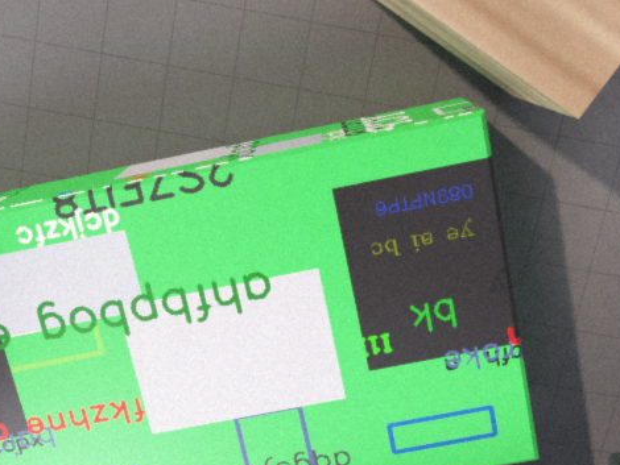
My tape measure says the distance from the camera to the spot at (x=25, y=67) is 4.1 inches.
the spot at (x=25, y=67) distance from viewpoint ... 4.1 inches.
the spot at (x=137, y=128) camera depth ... 4.2 inches.
